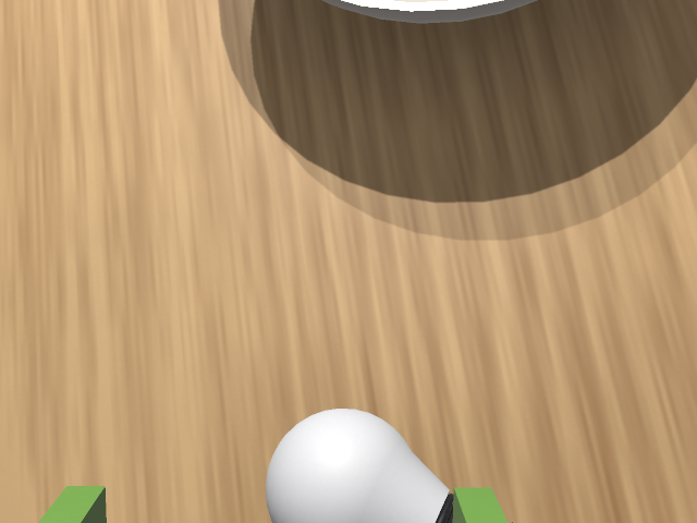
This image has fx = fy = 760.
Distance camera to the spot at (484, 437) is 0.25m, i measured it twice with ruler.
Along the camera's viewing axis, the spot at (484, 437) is 0.25m out.
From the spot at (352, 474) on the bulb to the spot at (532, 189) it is 0.123m.
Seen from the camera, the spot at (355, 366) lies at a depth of 0.263m.
